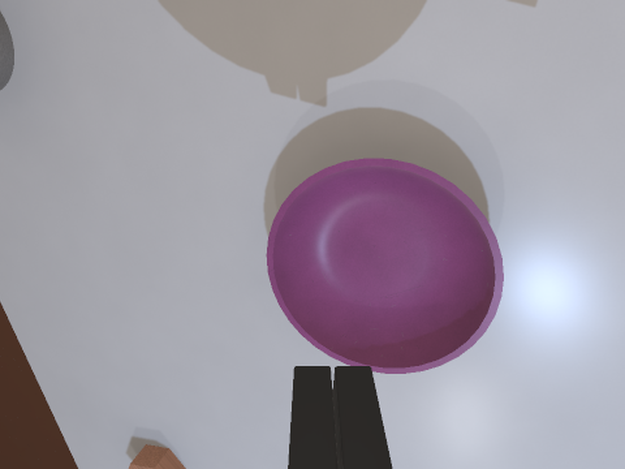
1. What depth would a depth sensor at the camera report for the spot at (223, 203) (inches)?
about 9.2 inches
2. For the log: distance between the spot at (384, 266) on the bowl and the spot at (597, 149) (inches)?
about 3.7 inches
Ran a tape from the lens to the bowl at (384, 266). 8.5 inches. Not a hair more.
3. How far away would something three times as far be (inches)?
25.5 inches
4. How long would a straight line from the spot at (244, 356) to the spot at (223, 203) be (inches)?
about 3.5 inches
